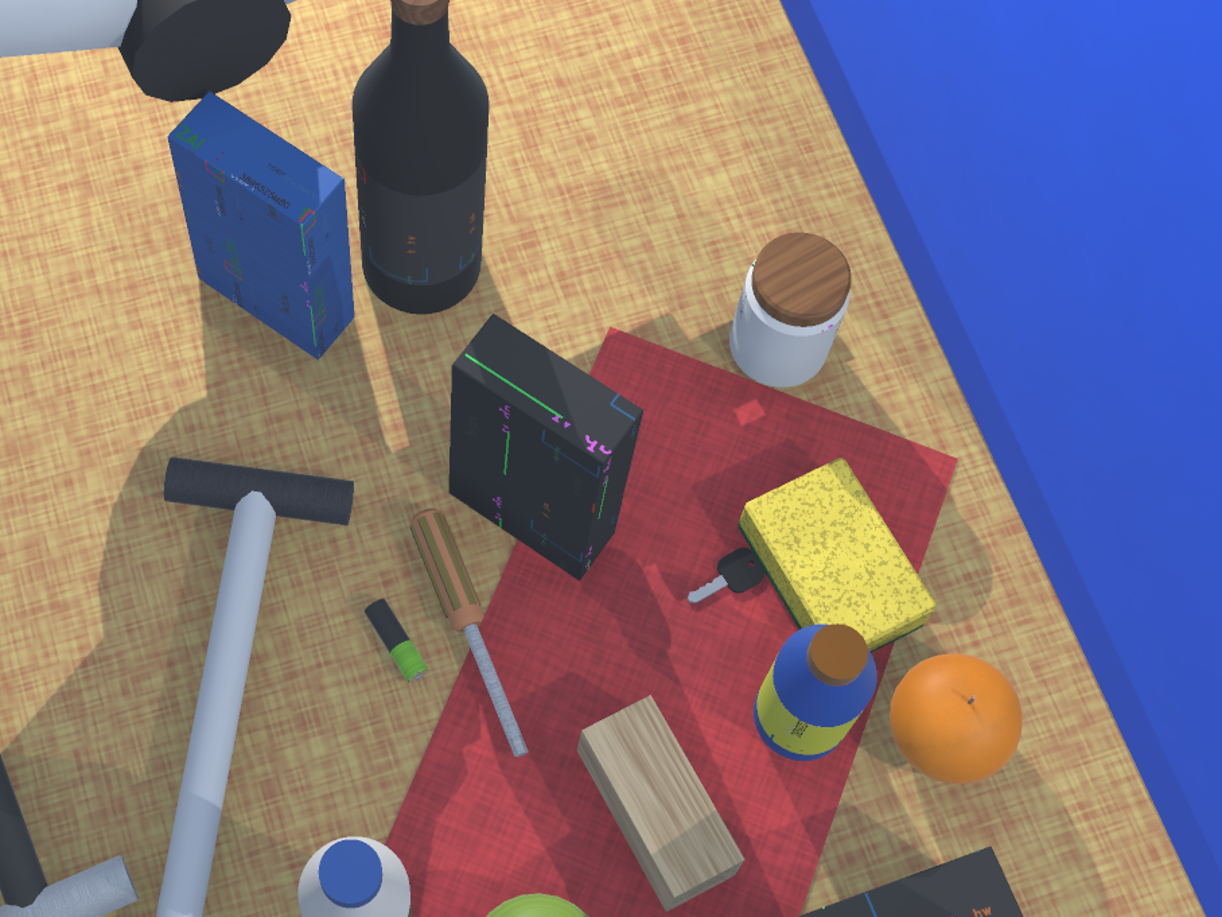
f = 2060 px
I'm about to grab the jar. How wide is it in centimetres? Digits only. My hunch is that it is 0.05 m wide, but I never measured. 5.8
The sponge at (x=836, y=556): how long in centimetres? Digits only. 10.8
